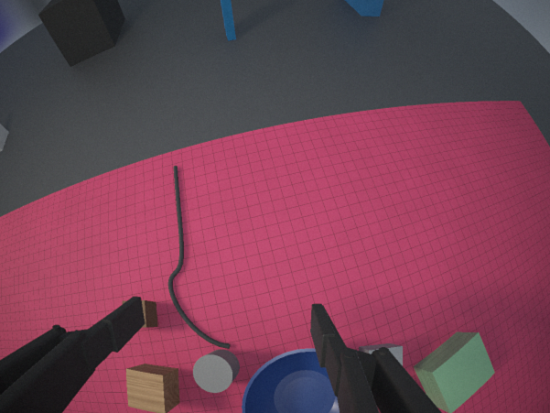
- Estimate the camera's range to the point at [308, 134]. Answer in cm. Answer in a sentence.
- Its depth is about 35.4cm.
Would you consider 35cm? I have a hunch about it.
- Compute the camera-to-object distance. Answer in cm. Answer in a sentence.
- The depth is 35.4cm.
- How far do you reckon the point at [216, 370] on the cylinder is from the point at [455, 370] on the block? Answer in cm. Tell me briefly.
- About 23.6cm apart.
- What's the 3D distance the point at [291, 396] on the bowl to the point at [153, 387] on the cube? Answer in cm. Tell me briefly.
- Straight line: 13.9cm.
